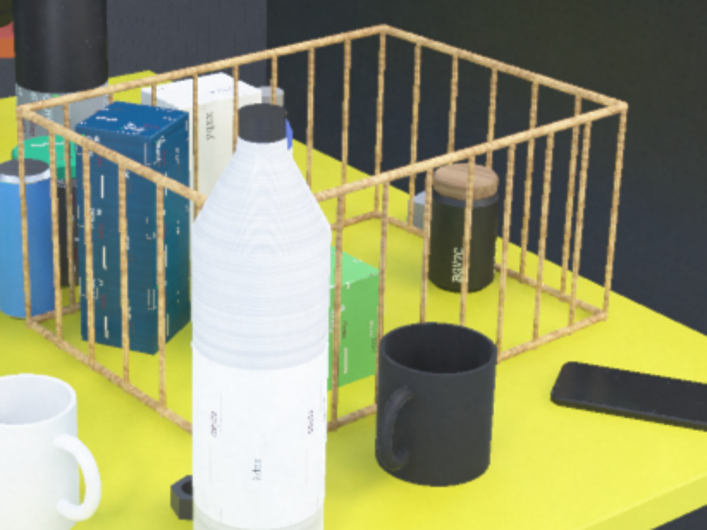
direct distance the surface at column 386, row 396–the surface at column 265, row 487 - 167 millimeters.
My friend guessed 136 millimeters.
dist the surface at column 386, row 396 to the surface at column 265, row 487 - 167 millimeters.
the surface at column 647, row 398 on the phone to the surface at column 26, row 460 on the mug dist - 506 millimeters.
